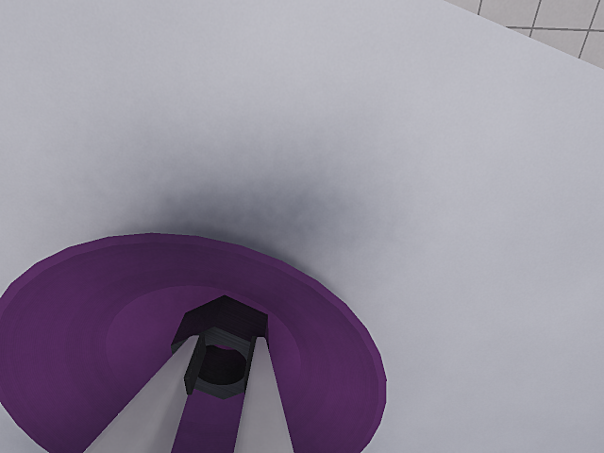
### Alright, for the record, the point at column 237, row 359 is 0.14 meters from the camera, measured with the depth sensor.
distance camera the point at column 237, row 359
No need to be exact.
0.14 meters

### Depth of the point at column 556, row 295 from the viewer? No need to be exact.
0.14 meters

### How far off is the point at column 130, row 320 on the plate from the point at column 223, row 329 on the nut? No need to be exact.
0.05 meters

